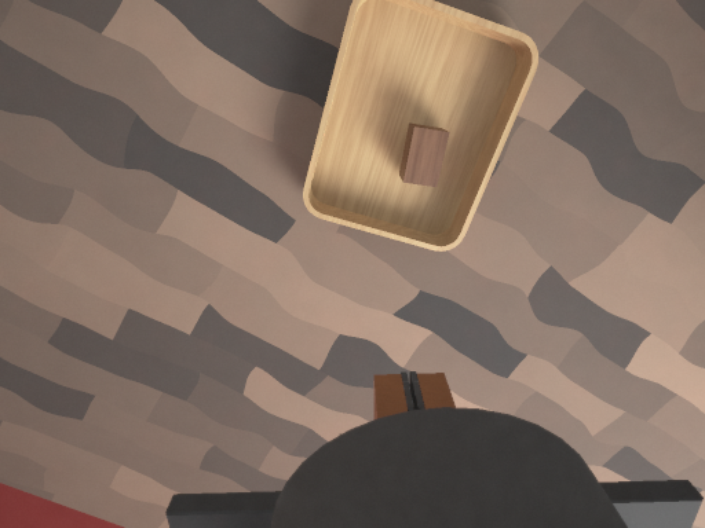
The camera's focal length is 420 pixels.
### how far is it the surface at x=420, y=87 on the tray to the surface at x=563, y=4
Approx. 8.7 cm.

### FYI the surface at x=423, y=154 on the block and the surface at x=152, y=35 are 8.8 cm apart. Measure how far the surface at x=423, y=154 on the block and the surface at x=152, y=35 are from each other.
8.8 cm.

